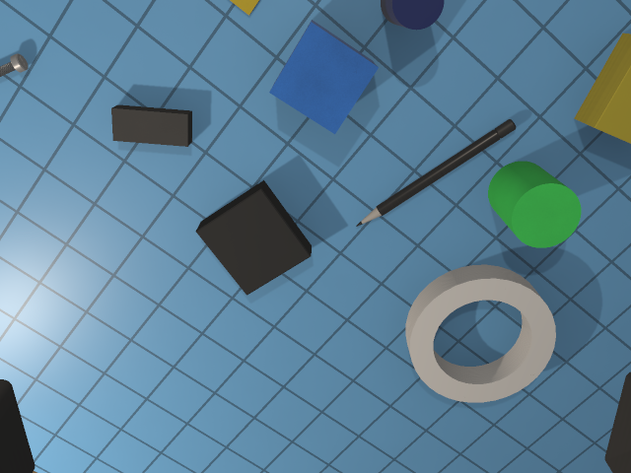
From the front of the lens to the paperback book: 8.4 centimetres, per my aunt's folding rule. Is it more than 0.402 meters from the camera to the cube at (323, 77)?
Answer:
No.
